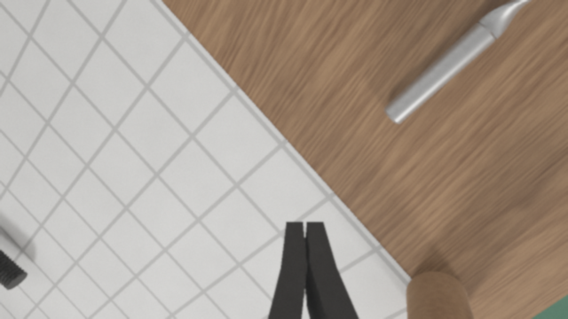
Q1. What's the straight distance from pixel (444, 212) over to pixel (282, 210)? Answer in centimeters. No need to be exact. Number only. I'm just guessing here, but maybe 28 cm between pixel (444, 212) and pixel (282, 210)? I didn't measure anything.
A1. 8

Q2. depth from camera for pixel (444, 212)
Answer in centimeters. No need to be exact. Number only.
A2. 17

